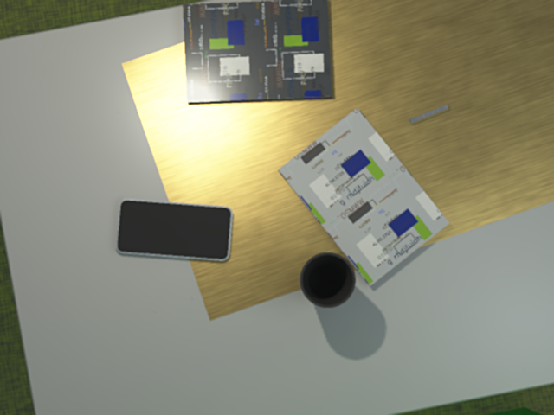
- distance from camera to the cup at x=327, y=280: 1.53 meters.
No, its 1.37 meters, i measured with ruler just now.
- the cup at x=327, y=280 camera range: 1.37 meters.
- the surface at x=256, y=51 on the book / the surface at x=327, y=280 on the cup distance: 0.28 meters.
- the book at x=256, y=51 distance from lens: 1.38 meters.
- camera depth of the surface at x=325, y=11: 1.38 meters.
